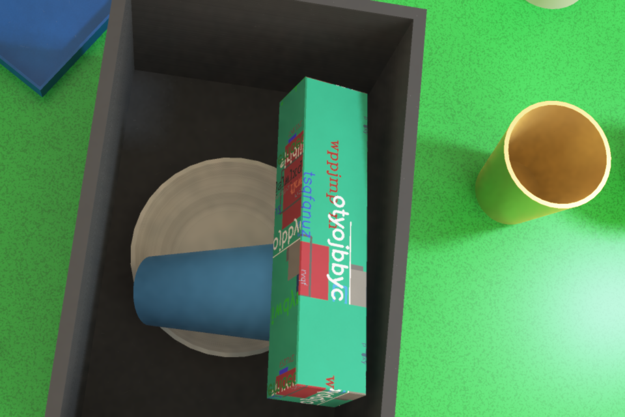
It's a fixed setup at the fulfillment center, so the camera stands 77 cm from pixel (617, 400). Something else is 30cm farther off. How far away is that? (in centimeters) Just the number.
107
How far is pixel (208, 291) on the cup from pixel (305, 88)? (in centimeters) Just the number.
13.9
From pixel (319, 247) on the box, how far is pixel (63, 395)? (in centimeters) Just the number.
16.4
